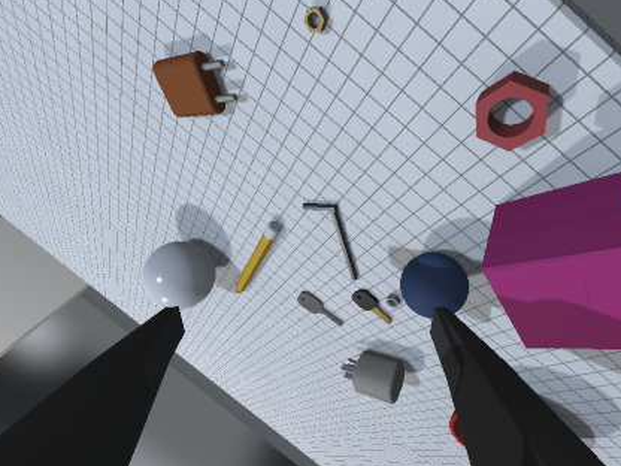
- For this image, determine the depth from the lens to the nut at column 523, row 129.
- approx. 14.3 centimeters
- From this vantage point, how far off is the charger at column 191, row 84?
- approx. 21.3 centimeters
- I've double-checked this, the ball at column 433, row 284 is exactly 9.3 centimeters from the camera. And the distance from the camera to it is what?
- 9.3 centimeters
